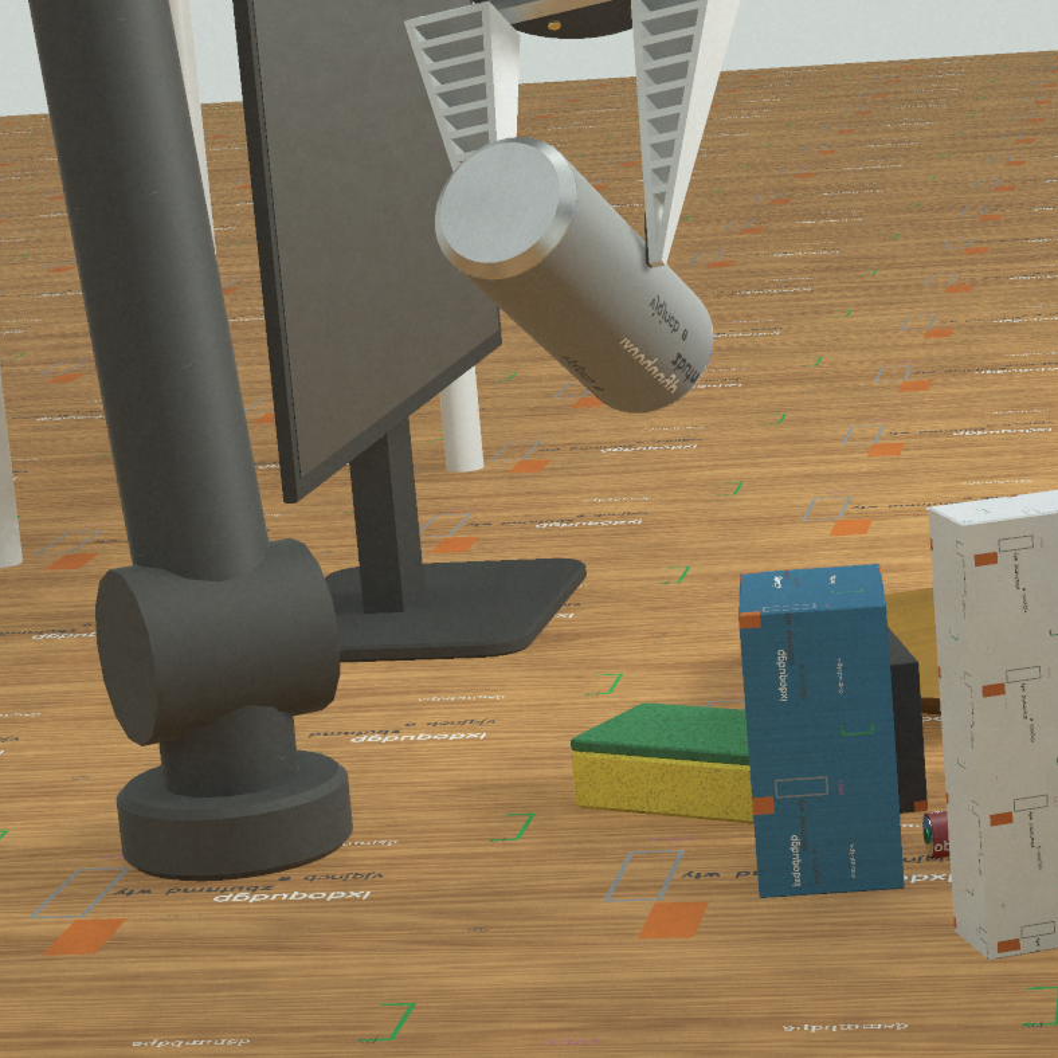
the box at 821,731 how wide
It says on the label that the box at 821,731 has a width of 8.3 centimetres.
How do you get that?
Physical span = 8.3 cm, as given
There's nothing to calculate: the width is 8.3 cm.
